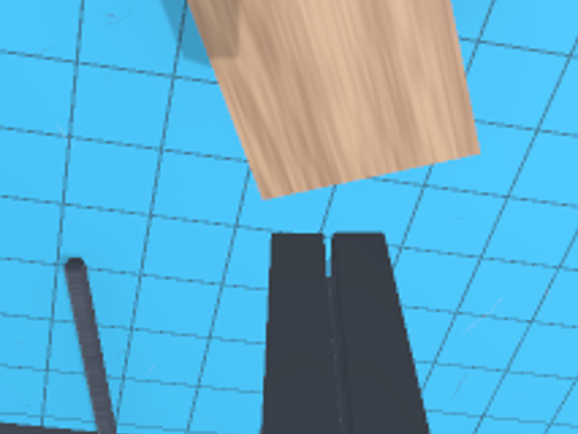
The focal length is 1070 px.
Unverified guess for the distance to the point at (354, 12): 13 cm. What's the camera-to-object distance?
15 cm
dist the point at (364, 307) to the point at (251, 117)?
6 cm
